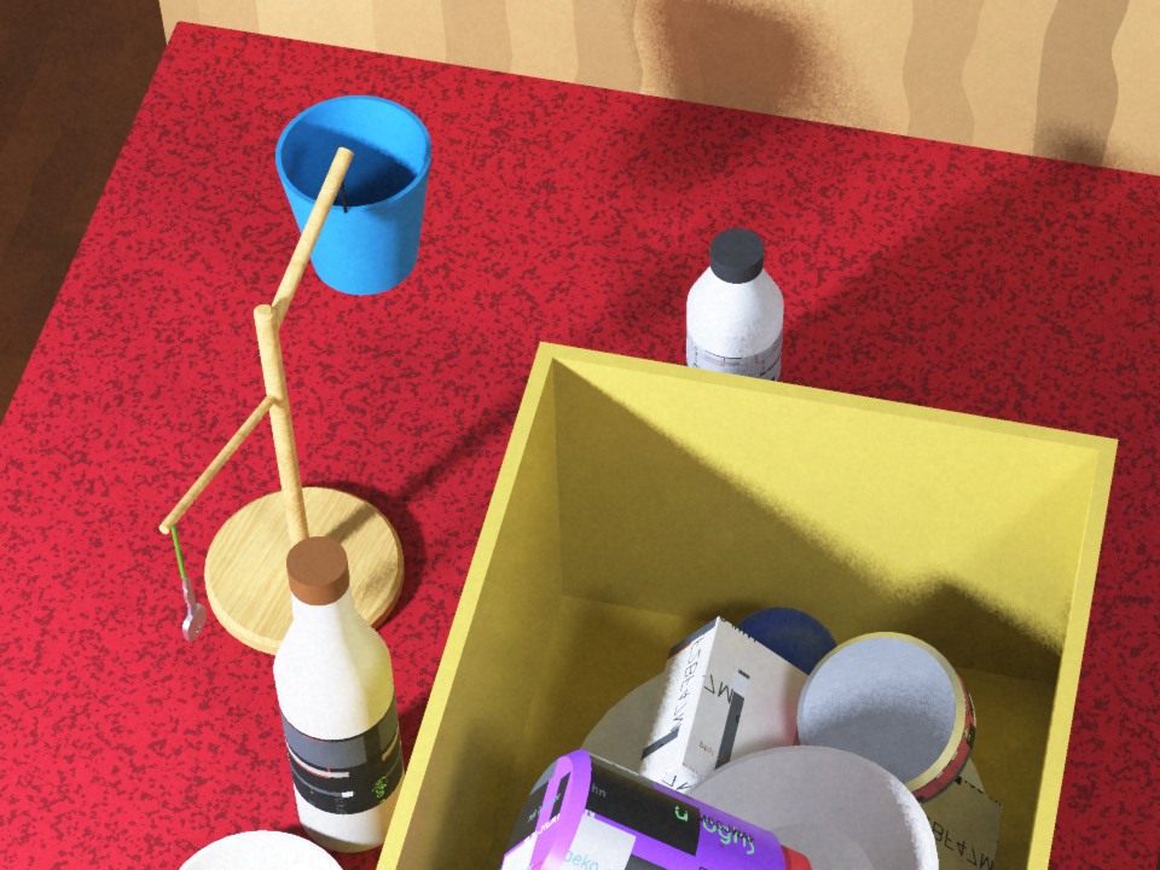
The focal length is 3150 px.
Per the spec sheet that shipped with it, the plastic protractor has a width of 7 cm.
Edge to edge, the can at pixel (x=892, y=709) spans 9 cm.
